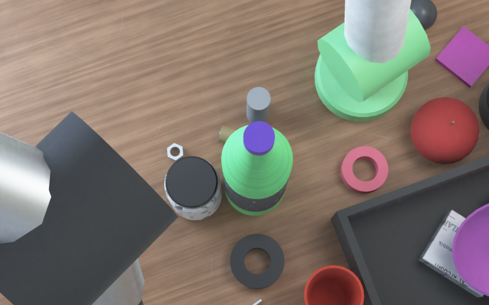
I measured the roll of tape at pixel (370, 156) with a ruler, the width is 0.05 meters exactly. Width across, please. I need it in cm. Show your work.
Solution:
Physical size ≈ 5.0 cm (your figure)
So the width is 5.0 cm.
